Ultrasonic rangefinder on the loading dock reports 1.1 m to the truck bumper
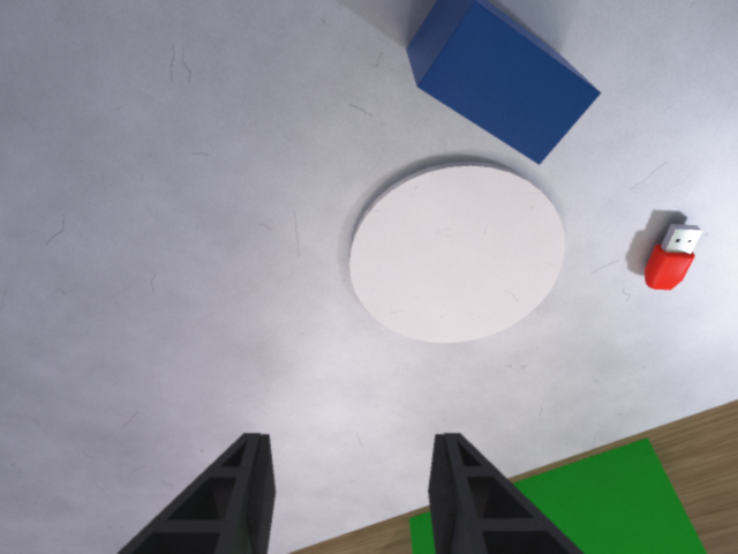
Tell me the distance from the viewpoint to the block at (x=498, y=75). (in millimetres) 165 mm.
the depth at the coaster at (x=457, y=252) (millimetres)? 247 mm.
